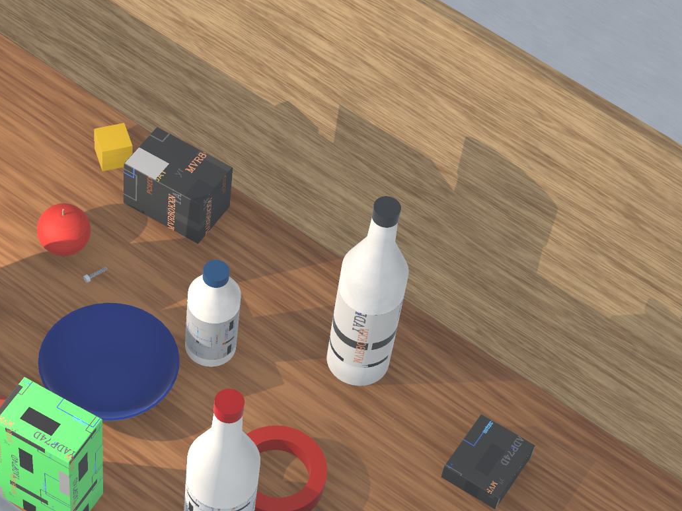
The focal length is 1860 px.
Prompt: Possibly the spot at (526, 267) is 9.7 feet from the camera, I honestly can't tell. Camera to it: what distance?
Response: The distance from the camera to the spot at (526, 267) is 8.3 feet.

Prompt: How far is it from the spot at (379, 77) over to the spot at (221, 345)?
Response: Straight-line distance, the spot at (379, 77) to the spot at (221, 345): 1.6 feet.

